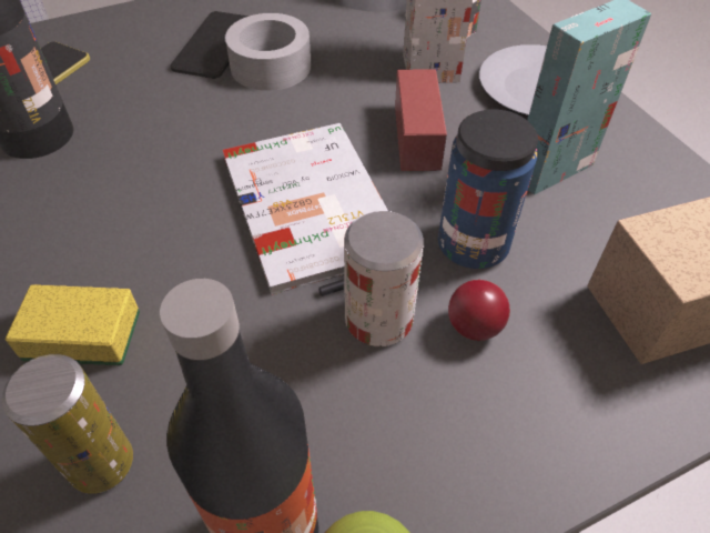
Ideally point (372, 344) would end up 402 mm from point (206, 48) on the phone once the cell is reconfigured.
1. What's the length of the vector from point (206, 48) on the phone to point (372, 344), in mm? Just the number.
538
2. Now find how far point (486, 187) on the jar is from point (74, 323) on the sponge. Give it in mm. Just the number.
388
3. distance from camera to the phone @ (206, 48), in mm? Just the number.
903
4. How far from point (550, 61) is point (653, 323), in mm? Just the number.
267
